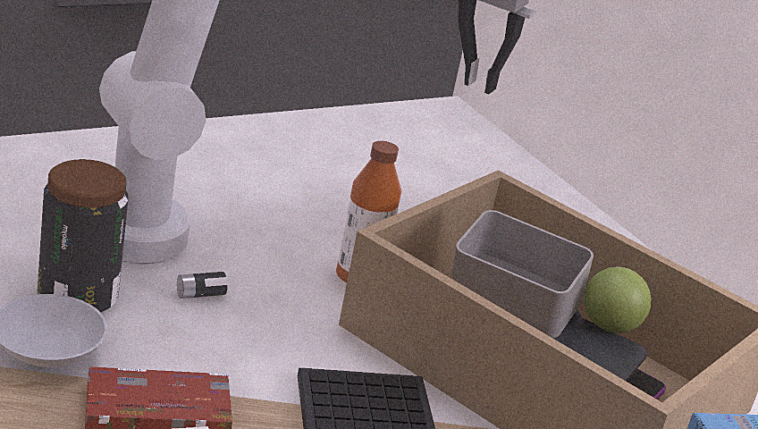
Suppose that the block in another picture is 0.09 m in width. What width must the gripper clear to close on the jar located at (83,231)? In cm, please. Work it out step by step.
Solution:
Distance from the camera ~ 135.6 cm
Edge pixels: (41, 230), (123, 238)
Apparent size = sqrt((123 - 41)**2 + (238 - 230)**2) = 82 px
Focal length ~ 1330 px
Actual size = distance from the camera * apparent size / focal length = 135.6 * 82 / 1330 = 8.4 cm
